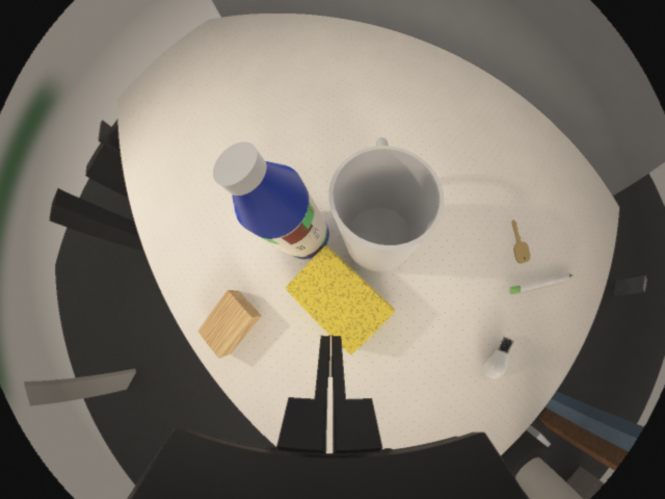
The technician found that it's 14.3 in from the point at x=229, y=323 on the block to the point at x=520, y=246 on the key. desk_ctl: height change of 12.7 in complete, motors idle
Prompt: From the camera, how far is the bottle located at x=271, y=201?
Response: approx. 5.3 in

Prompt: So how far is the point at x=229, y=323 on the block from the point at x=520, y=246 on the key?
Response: 14.3 in

